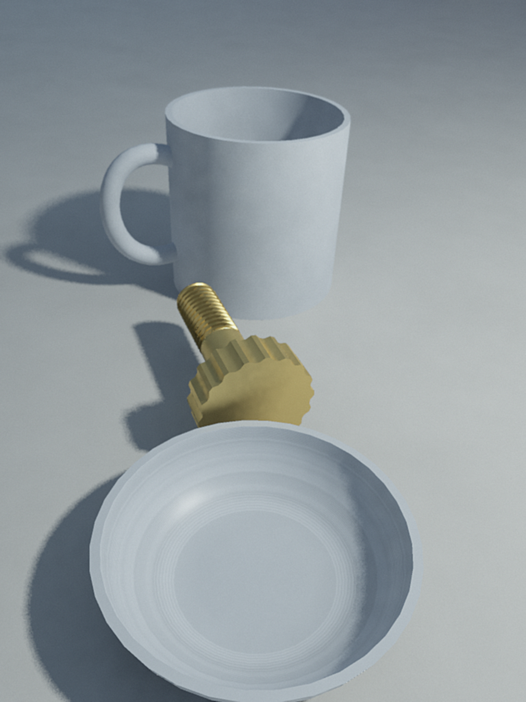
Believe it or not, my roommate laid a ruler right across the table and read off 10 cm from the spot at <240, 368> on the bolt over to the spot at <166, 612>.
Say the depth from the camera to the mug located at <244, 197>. 35.2 cm from the camera.
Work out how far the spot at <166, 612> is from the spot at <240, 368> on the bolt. It's 10 cm, as stated.
